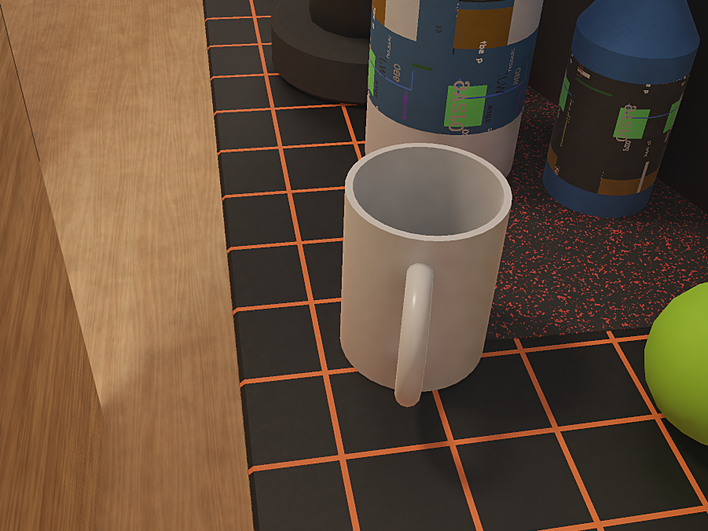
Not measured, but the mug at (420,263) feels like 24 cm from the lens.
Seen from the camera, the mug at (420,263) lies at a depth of 31 cm.
